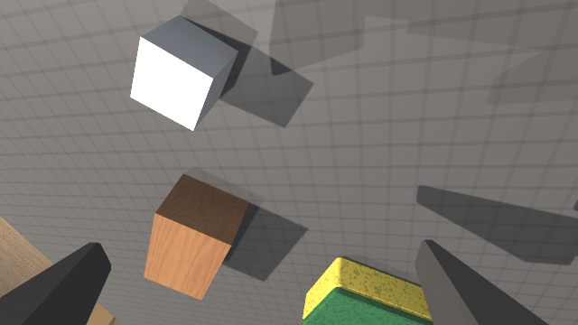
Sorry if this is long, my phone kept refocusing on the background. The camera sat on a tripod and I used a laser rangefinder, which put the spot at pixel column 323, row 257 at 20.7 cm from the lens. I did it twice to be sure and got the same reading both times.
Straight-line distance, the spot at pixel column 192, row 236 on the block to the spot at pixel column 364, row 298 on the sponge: 10.9 cm.
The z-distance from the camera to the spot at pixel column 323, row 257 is 20.7 cm.
